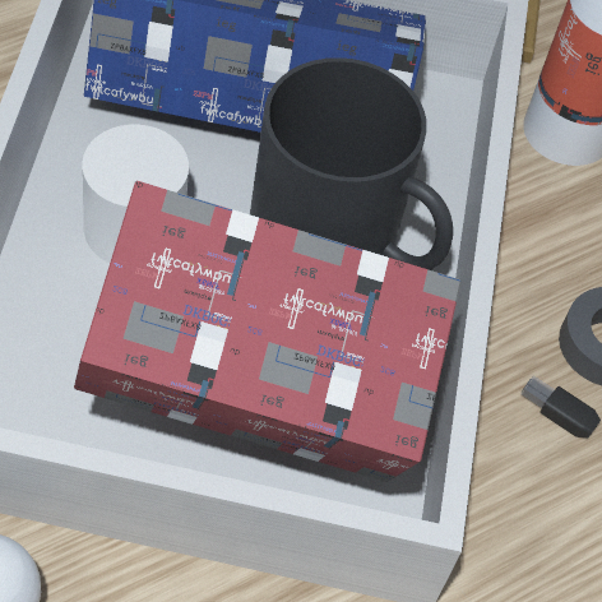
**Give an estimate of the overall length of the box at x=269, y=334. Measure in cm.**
That's around 17 centimetres.

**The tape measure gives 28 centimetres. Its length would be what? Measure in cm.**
It's 28 centimetres, as stated.

